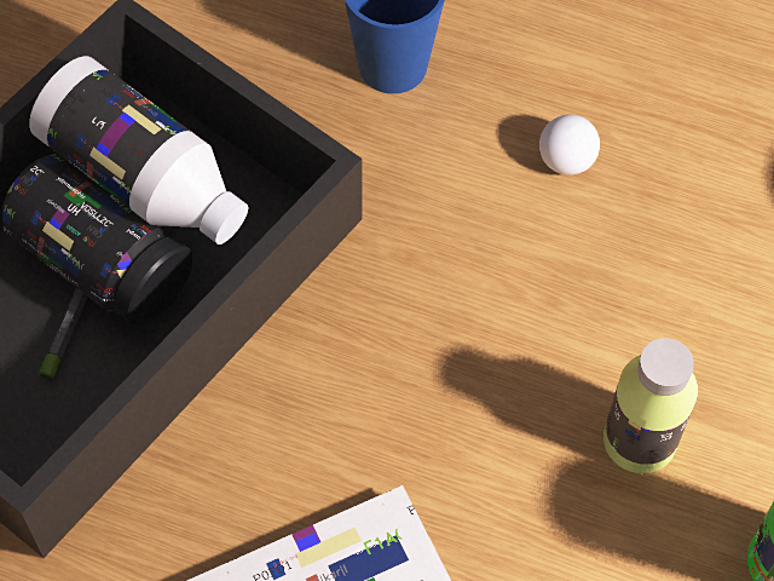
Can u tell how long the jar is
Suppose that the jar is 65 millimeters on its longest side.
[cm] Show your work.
True span = 6.5 cm (your figure)
Answer: 6.5 cm
